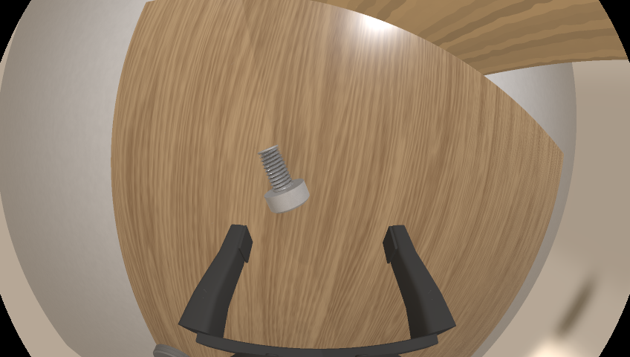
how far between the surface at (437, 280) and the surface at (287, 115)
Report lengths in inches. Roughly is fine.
~13 inches

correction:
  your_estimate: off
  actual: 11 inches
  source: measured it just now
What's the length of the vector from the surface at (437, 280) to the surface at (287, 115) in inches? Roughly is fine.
I'll go with the given 11 inches.

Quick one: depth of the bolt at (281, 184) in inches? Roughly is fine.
6 inches from the camera.

